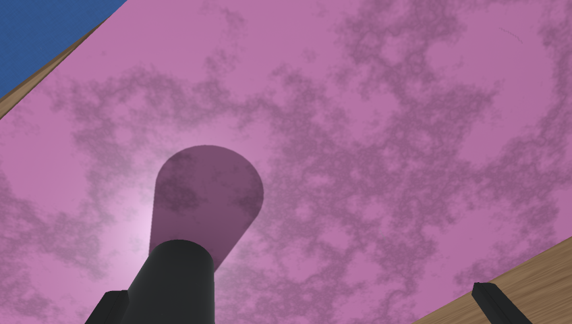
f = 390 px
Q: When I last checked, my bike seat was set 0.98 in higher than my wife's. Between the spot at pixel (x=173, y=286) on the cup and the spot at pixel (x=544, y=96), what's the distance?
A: 9.6 in
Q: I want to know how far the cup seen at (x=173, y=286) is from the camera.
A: 8.7 in
